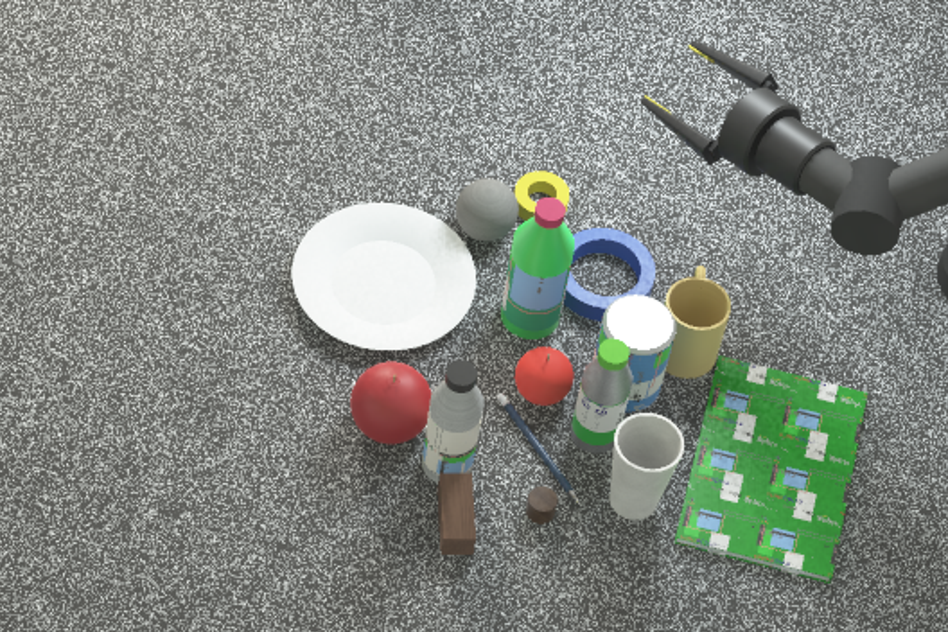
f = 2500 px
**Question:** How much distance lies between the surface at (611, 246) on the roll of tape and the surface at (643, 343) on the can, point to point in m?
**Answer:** 0.22 meters

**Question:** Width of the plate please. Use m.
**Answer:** 0.19 meters

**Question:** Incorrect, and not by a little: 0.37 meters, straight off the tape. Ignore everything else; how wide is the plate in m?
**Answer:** 0.37 meters

